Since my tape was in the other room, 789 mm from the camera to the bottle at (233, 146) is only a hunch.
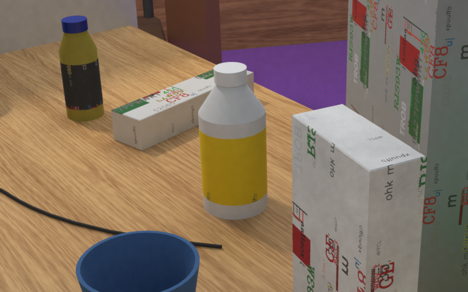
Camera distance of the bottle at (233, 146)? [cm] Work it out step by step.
Real span ≈ 6.1 cm
Edges: (199, 141), (266, 139)
Span in the image = √((266 − 199)² + (141 − 139)²) = 67 px
Focal length ≈ 820 px
Distance from the camera = focal length × real span ÷ span in the image = 820 × 6.1 ÷ 67 = 74.7 cm
